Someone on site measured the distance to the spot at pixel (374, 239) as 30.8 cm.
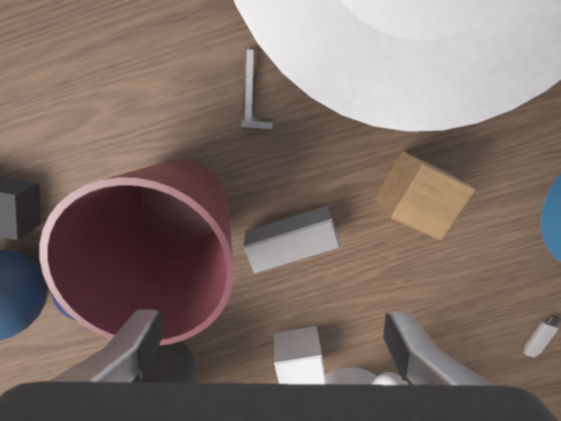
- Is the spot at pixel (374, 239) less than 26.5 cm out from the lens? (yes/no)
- No.
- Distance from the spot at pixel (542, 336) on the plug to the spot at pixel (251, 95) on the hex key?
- Straight line: 33.9 cm.
